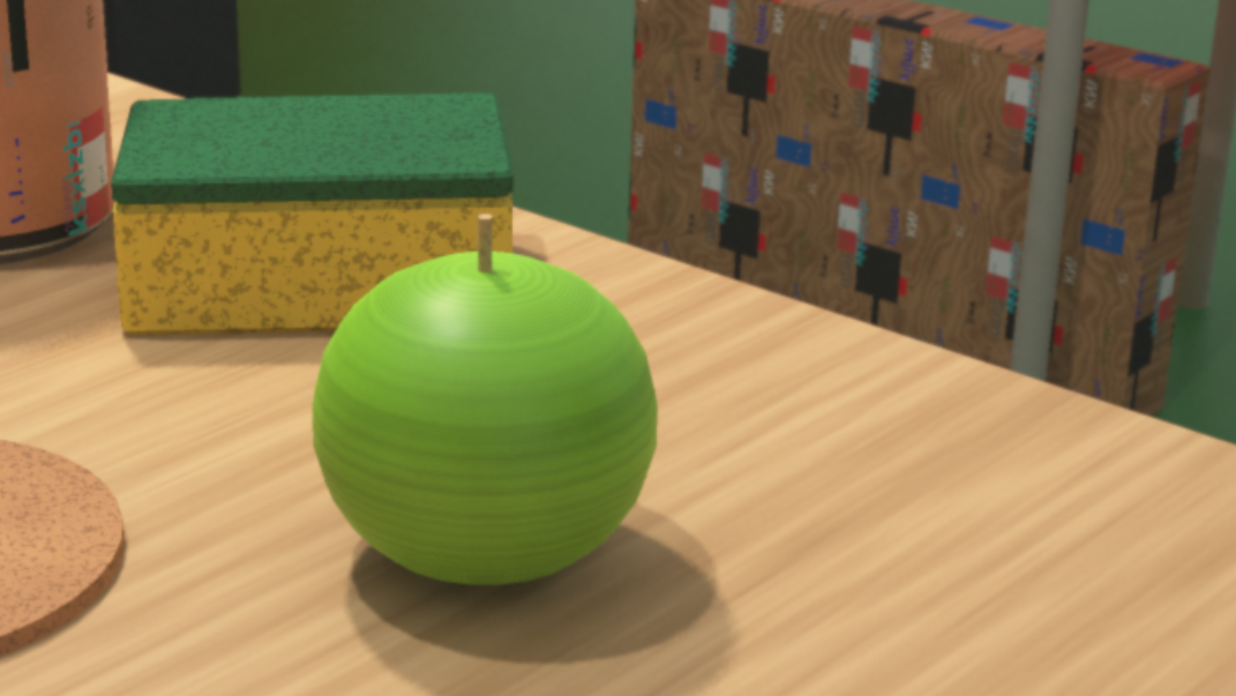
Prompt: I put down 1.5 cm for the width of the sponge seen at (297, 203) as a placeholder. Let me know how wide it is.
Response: Something like 8.9 cm.

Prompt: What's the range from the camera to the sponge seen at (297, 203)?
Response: Roughly 50.6 cm.

